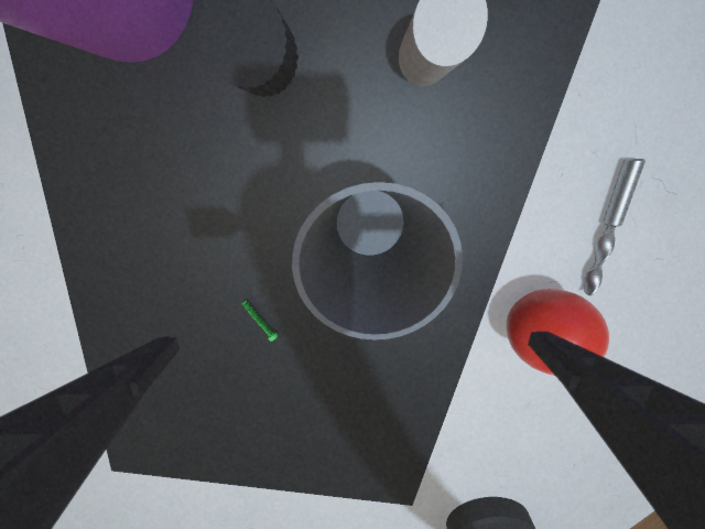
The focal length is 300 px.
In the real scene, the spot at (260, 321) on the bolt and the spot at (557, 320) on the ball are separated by 19.9 cm, point to point.
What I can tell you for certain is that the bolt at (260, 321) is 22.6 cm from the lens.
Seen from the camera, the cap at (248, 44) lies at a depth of 13.9 cm.
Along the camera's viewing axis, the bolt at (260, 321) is 22.6 cm out.
